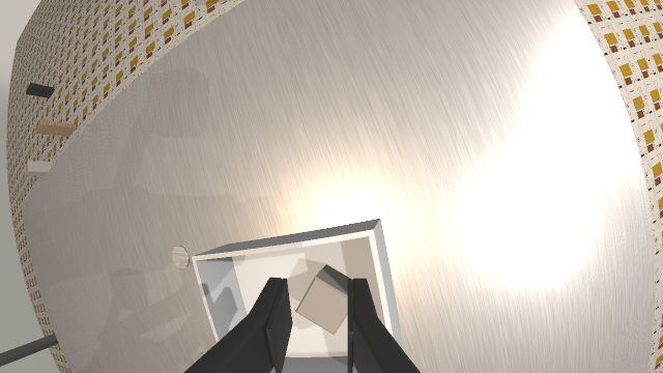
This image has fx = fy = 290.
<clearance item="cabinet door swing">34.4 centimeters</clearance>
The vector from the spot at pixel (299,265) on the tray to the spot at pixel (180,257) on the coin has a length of 12.5 centimeters.
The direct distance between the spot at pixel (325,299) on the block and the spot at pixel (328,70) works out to 16.7 centimeters.
